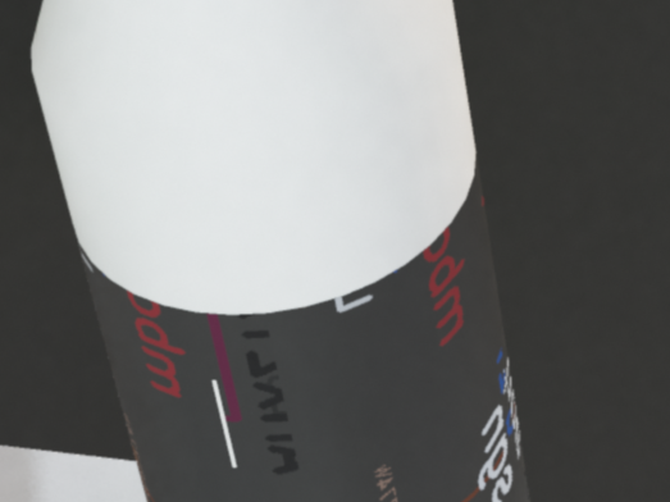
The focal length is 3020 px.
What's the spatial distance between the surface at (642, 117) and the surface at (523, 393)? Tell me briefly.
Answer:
A string stretched from the surface at (642, 117) to the surface at (523, 393) would measure 27.3 centimeters.
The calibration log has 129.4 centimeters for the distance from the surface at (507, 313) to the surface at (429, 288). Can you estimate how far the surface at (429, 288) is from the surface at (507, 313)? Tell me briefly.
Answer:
The 3D distance between the surface at (507, 313) and the surface at (429, 288) comes to 129.4 centimeters.
